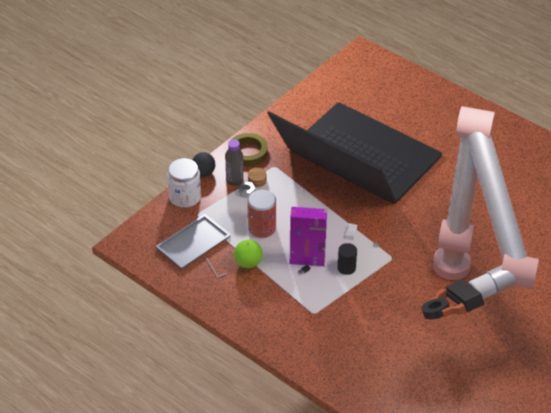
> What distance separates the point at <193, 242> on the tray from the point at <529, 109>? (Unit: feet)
6.5
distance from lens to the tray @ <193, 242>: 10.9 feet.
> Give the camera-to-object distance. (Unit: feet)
10.9
